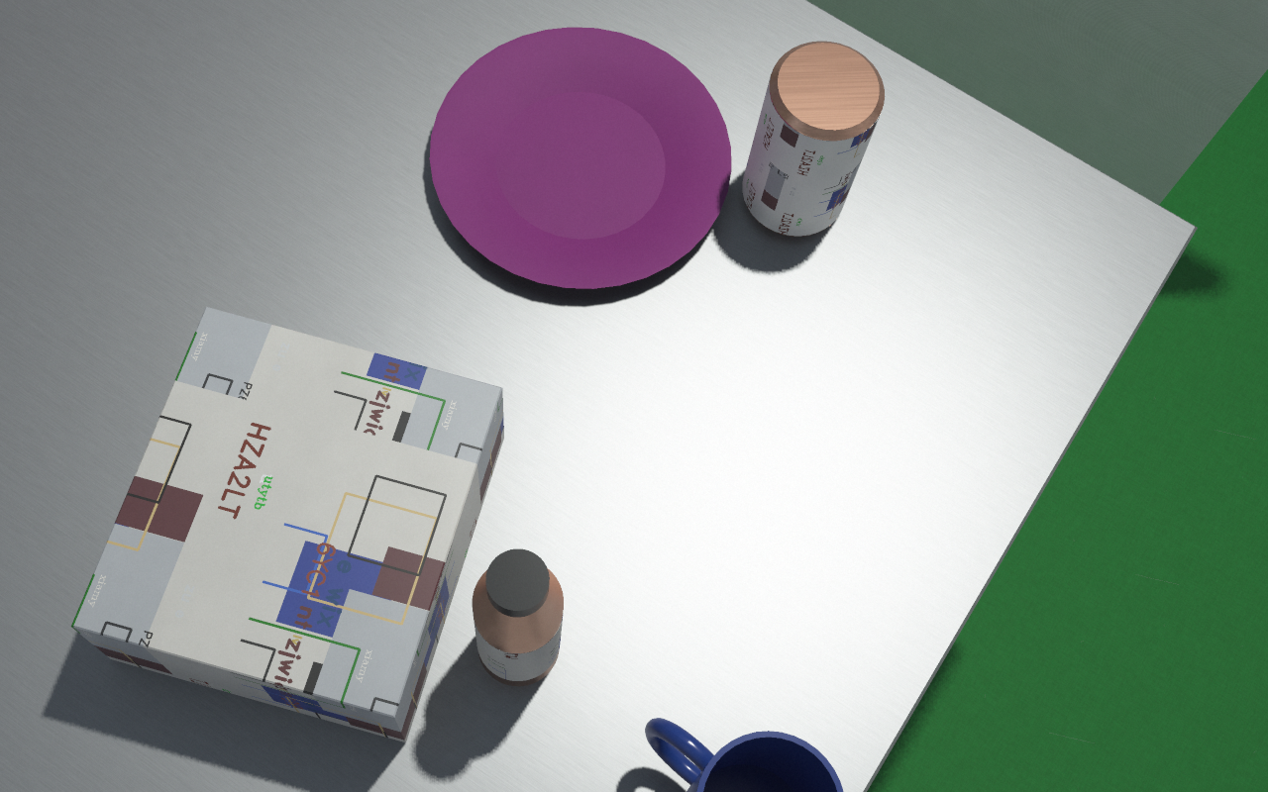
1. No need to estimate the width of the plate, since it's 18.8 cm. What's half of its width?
9.4 cm
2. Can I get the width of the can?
6.3 cm
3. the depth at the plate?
94.7 cm
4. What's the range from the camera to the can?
83.1 cm
